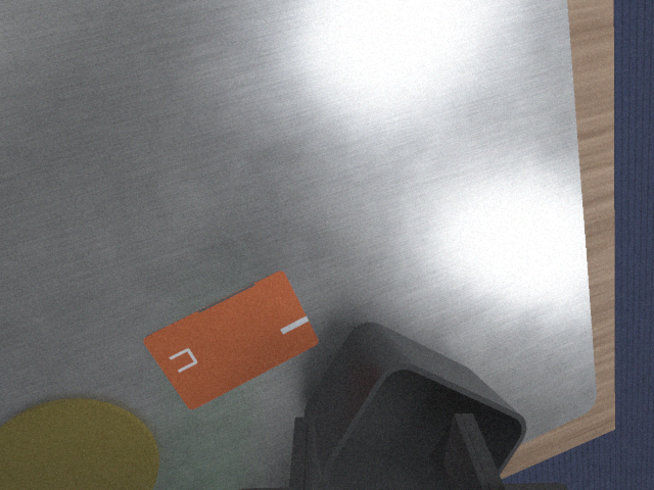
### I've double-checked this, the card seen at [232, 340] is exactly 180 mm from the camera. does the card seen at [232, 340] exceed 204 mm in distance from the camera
nope

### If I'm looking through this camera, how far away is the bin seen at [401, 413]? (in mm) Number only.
212

